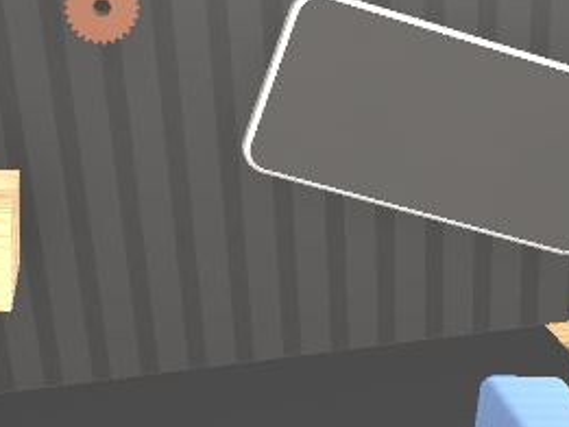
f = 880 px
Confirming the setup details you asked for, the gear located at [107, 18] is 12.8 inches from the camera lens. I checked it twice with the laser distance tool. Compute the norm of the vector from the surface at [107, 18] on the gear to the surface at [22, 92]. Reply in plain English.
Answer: 1.9 inches
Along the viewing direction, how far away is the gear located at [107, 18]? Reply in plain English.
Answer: No need to estimate: it's 12.8 inches.
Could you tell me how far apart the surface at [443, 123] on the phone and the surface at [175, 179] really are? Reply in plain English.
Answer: 4.5 inches
